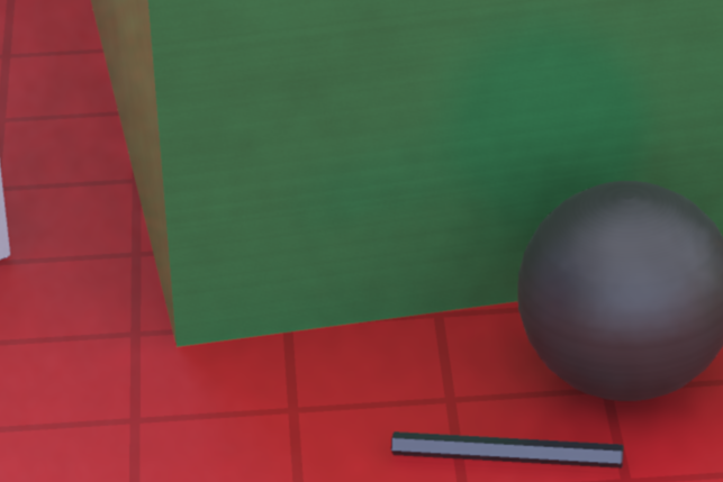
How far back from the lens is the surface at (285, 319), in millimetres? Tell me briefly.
Around 1002mm.

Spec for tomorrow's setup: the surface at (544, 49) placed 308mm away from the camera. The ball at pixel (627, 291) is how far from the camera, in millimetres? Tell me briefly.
Approximately 922mm.

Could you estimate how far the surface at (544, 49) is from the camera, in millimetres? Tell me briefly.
Depth: 968mm.

